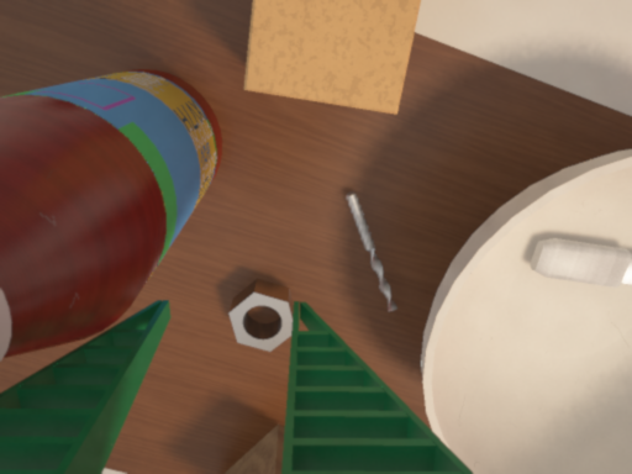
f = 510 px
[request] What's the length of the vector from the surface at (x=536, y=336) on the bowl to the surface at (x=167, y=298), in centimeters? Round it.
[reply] roughly 17 centimetres
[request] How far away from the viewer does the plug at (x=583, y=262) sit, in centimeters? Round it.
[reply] Around 21 centimetres.
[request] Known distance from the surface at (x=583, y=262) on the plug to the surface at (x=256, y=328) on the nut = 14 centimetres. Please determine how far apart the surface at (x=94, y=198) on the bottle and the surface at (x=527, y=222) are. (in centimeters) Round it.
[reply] Straight line: 17 centimetres.
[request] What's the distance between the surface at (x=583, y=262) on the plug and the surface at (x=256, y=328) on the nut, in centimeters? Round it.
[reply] The stated value is 14 centimetres.
